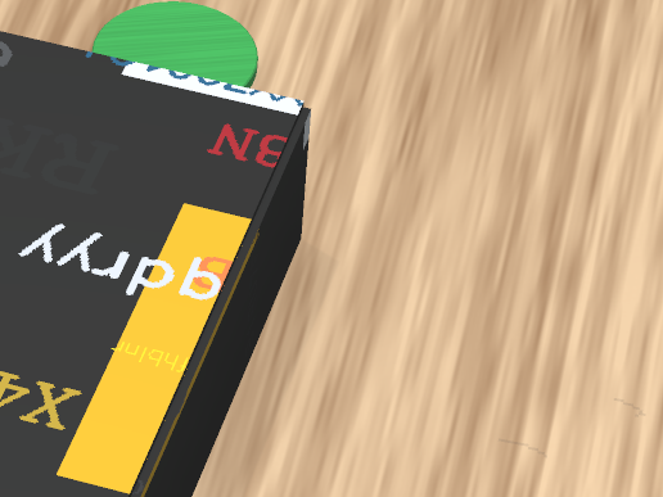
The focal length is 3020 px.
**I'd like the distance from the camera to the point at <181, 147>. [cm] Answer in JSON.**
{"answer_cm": 36.5}

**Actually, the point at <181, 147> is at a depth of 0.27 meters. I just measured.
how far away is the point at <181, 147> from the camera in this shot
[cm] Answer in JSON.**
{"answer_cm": 27}

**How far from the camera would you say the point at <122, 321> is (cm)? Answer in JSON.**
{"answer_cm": 25.4}

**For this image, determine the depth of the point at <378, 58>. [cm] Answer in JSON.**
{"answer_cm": 30.7}

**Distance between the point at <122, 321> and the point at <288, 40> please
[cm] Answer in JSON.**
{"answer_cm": 6.3}

